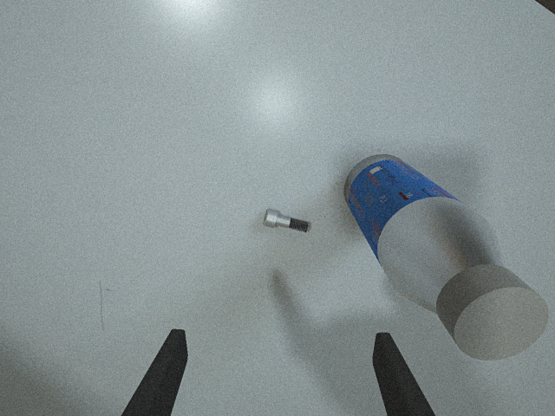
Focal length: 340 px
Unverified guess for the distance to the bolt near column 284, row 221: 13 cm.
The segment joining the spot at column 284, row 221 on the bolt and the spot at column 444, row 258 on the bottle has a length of 12.2 cm.
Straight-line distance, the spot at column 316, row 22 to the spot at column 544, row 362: 34.1 cm.
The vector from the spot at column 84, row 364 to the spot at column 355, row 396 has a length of 24.2 cm.
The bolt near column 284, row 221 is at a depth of 23.1 cm.
